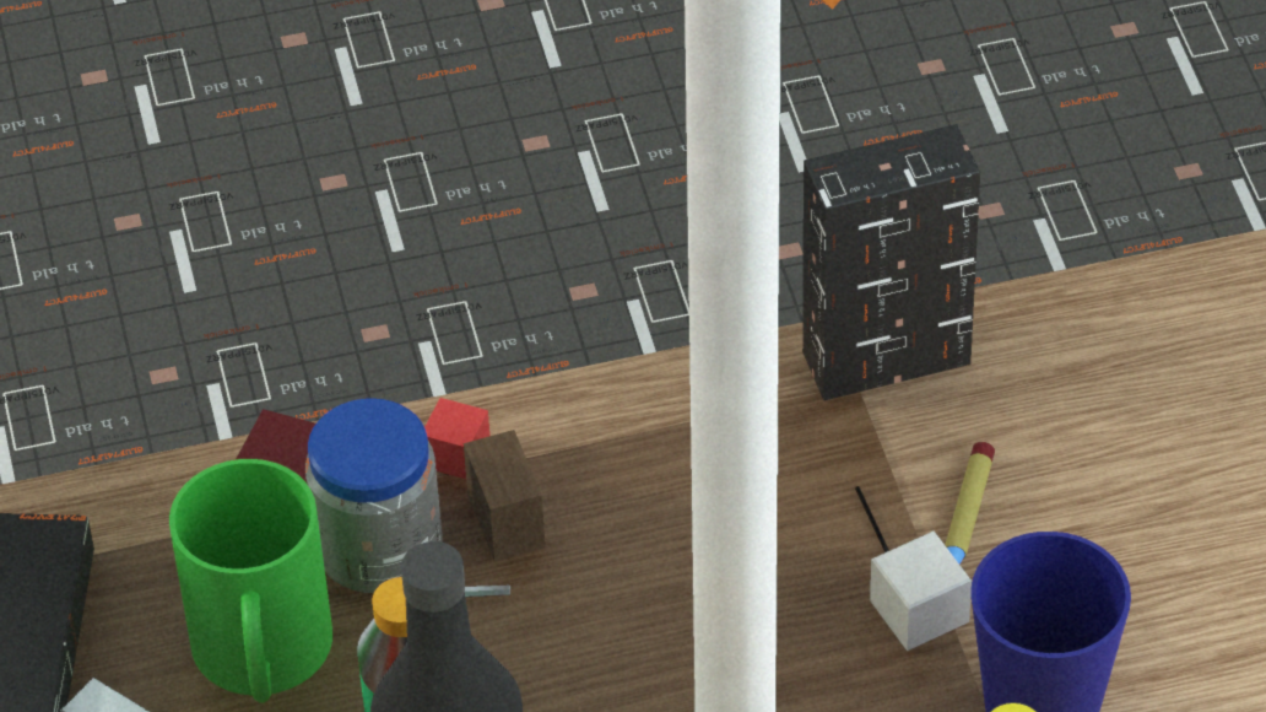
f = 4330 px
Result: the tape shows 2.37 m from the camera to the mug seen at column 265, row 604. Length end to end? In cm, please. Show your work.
Distance = 237.0 cm (from the question)
Opposite edges: (233, 460), (272, 692)
Apparent span = √((272 − 233)² + (692 − 460)²) = 235 px
Physical span = distance × apparent span ÷ focal length = 237.0 × 235 ÷ 4330 = 12.9 cm
